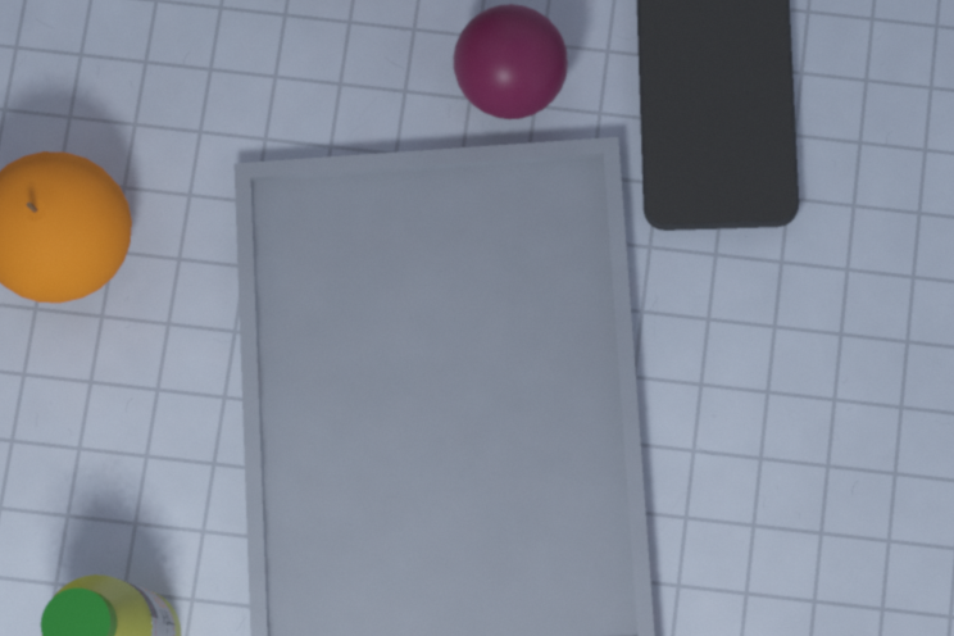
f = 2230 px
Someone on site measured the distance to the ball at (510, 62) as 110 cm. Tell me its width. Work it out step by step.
Depth ≈ 110.0 cm (your figure)
Edge pixels: (453, 61), (567, 61)
Apparent span = 567 - 453 = 114 px
Real span = depth · apparent span / focal length = 110.0 · 114 / 2230 = 5.6 cm
